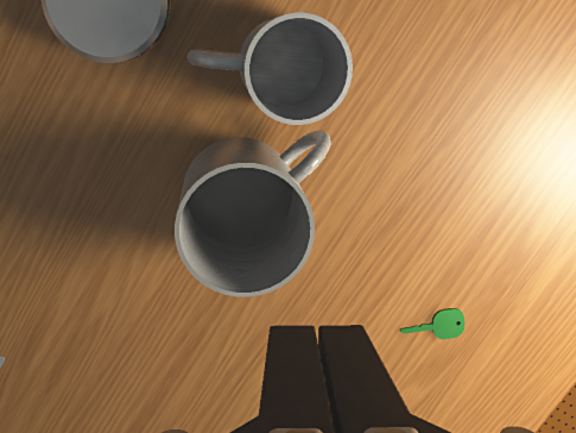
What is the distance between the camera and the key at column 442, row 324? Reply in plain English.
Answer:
That's 0.553 m.
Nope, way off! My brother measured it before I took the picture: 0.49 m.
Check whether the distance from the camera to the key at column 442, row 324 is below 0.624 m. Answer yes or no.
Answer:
yes
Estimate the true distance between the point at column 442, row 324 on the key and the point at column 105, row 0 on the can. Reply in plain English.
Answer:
Straight line: 0.333 m.
